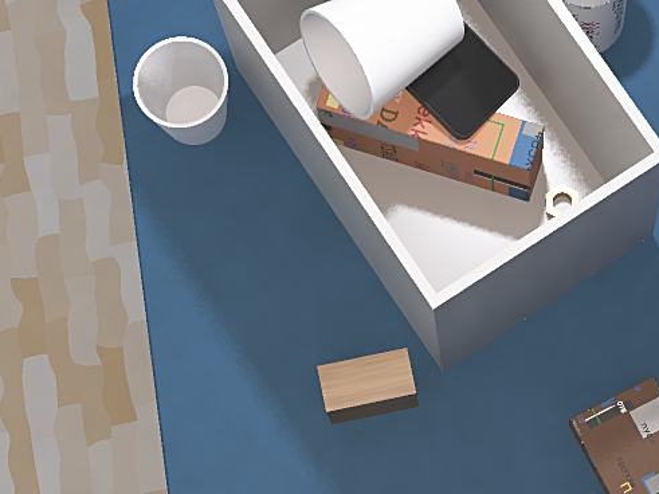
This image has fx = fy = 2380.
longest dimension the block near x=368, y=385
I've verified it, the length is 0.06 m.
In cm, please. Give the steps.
Physical size = 6.0 cm (as stated)
So the length is 6.0 cm.
